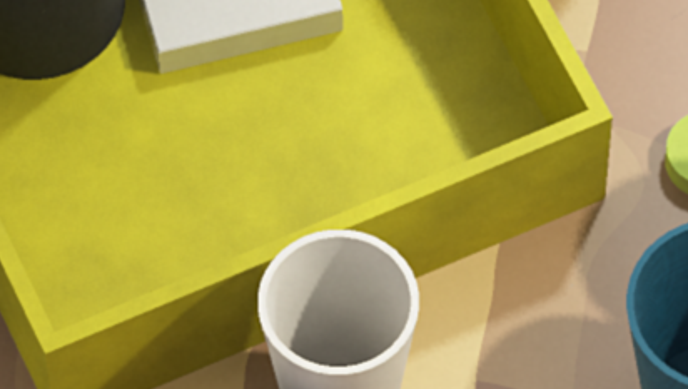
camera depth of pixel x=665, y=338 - 2 metres
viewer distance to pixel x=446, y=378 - 2 metres
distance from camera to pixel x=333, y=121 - 2.1 metres
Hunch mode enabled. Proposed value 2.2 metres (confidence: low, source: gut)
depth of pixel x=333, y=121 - 2.1 metres
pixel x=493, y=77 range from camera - 2.1 metres
